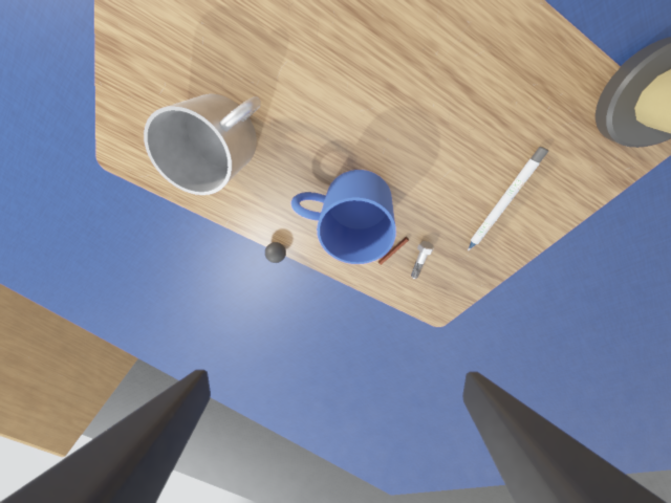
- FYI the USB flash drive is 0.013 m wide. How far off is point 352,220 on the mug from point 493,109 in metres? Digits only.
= 0.196
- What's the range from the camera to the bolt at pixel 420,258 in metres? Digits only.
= 0.392
